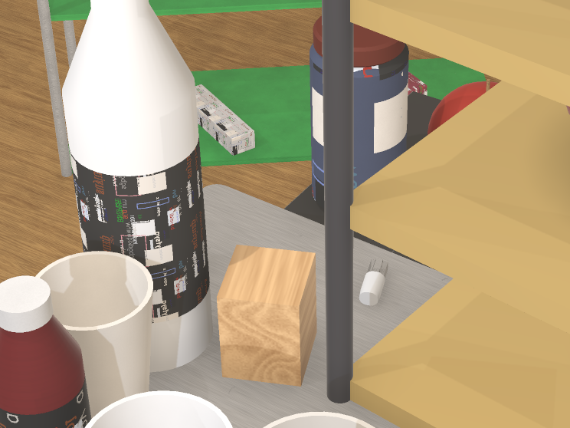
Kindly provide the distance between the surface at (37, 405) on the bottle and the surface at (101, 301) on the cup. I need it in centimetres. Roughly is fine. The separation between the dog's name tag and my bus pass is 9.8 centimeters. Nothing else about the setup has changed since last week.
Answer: From the surface at (37, 405) on the bottle to the surface at (101, 301) on the cup it is 13 centimeters.
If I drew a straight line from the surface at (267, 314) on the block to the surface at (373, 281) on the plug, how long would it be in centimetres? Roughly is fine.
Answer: As the crow flies, the surface at (267, 314) on the block to the surface at (373, 281) on the plug is 12 centimeters.
